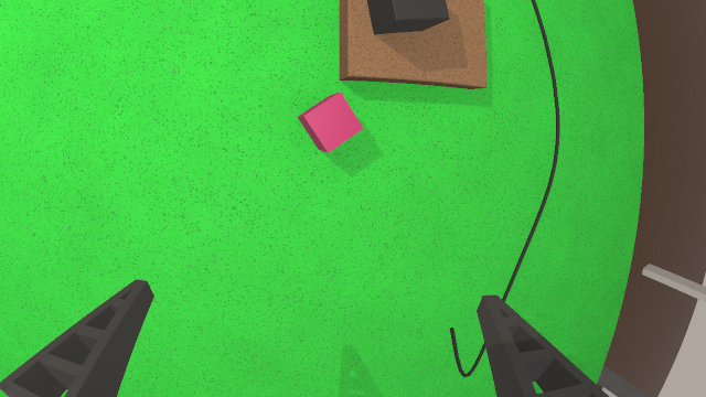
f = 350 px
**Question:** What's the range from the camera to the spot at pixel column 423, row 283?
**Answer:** 27.6 cm.

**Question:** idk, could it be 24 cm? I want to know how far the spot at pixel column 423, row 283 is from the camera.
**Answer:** 27.6 cm.

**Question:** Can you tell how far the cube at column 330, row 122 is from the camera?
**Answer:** 19.9 cm.

